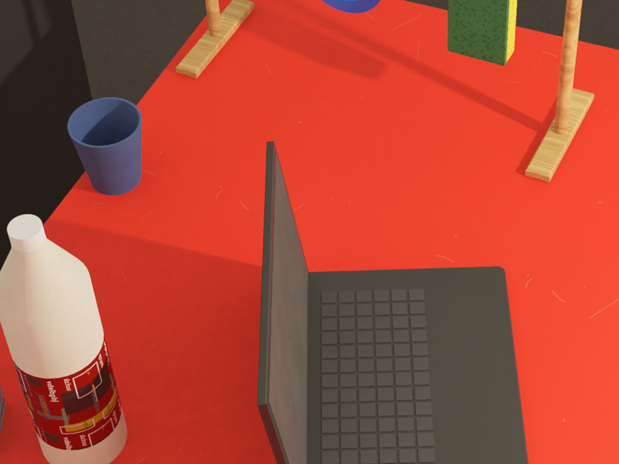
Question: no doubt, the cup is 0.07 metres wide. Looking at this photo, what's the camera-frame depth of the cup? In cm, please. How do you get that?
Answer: Actual size = 7.0 cm, as given
Edges: (75, 146), (141, 146)
Apparent size = 141 - 75 = 66 px
Focal length: about 1430 px
Distance = focal length * actual size / apparent size = 1430 * 7.0 / 66 = 151.7 cm
